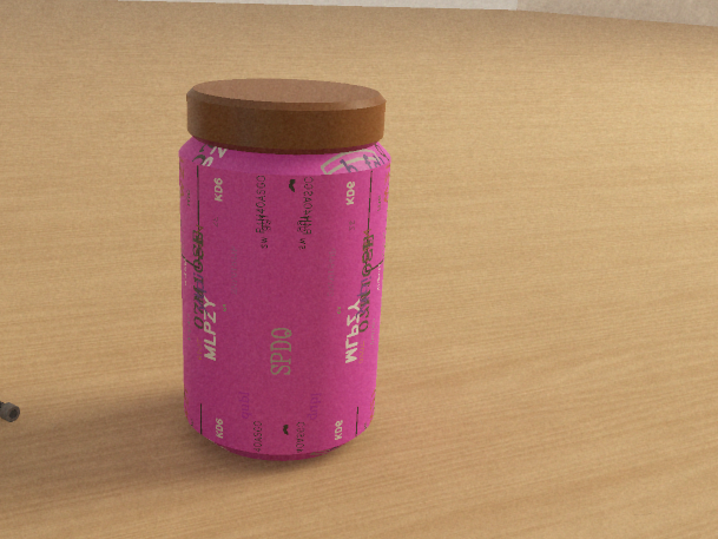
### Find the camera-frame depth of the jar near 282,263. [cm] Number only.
25.7

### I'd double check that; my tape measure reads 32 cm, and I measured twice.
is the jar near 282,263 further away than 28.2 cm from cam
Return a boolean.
true

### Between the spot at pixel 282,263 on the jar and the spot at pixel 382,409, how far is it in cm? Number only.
11.5

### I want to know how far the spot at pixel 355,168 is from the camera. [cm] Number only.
32.1

